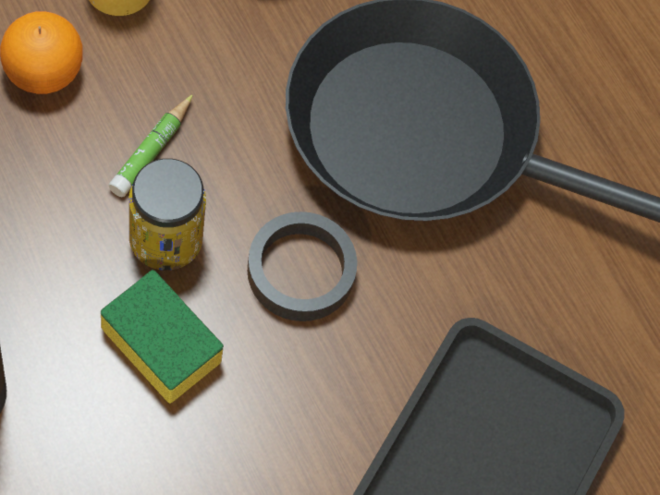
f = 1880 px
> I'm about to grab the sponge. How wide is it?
approx. 7cm
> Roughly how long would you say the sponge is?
approx. 10cm
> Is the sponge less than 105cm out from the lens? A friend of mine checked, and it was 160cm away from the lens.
no
